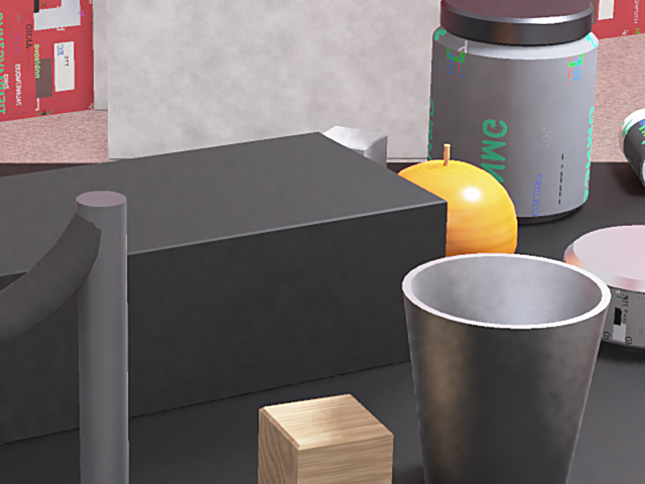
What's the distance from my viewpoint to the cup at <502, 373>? The cup at <502, 373> is at a depth of 80.9 cm.
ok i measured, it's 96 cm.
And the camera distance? Measured from the camera, the cup at <502, 373> is 96 cm away.
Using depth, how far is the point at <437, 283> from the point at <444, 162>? The point at <437, 283> and the point at <444, 162> are 21.4 cm apart.
